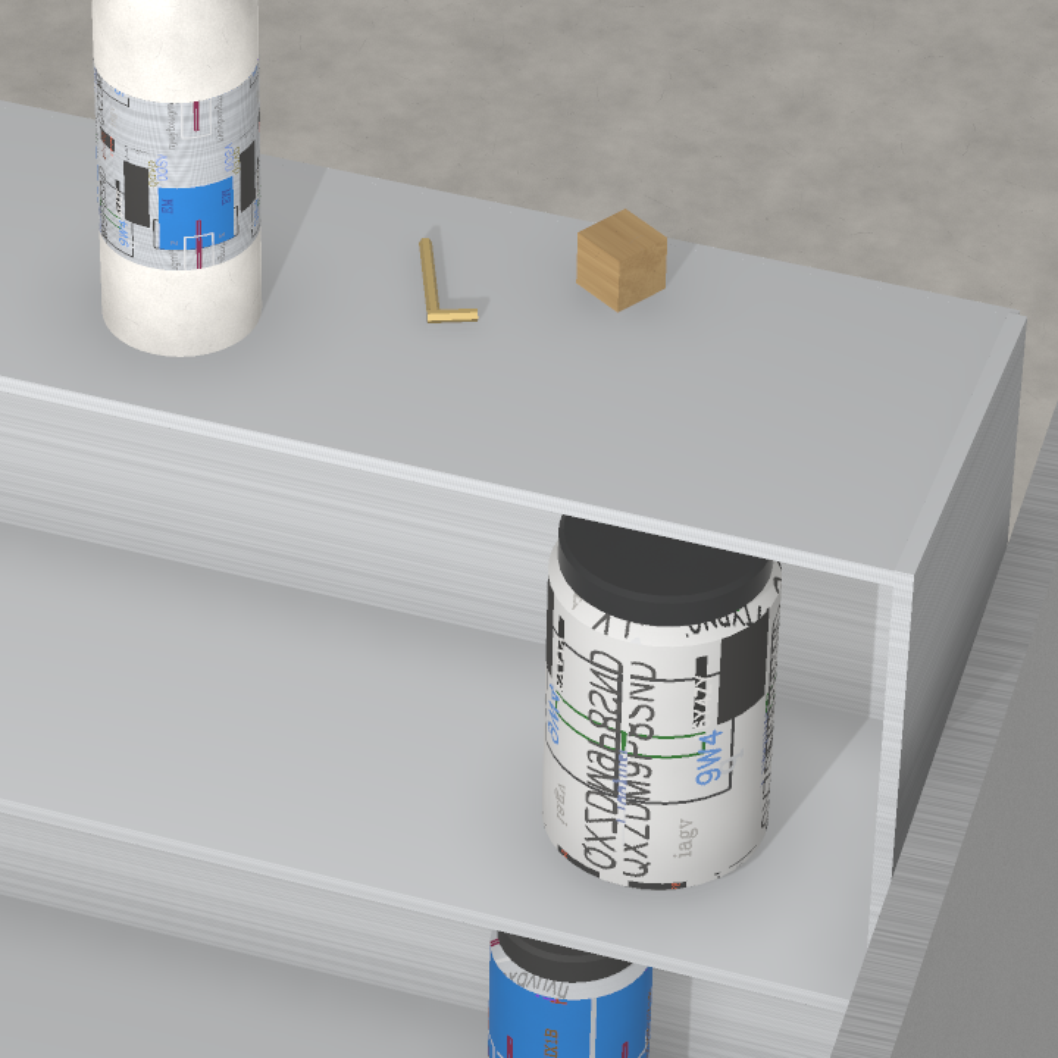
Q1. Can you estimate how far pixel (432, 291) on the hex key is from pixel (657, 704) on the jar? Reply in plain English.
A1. Roughly 18 cm.

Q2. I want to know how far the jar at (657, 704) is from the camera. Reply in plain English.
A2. The jar at (657, 704) sits about 229 cm away.

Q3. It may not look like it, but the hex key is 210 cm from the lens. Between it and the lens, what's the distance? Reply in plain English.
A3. 210 cm.

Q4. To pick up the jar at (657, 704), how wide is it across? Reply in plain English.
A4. 8 cm

